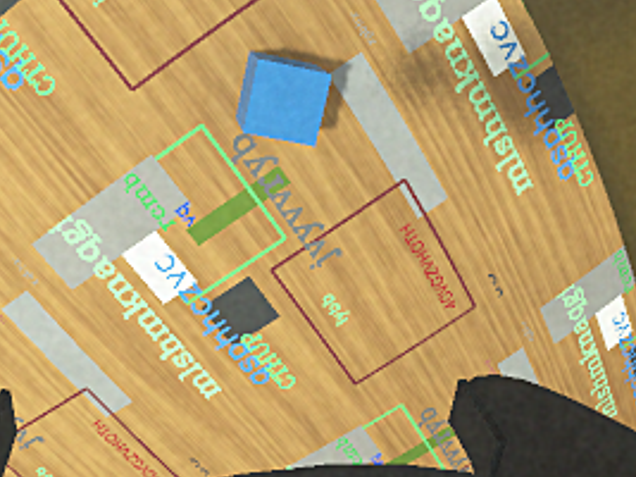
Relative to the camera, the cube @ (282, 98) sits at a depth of 343 millimetres.
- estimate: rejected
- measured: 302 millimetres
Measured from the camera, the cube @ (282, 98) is 302 millimetres away.
